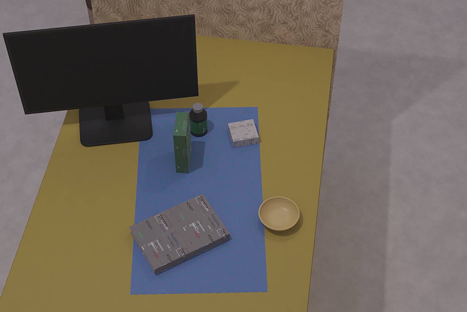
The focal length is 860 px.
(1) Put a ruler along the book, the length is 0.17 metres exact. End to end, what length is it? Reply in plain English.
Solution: I'll go with the given 0.17 metres.
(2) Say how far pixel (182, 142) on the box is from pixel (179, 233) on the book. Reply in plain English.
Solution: I get 0.19 metres.
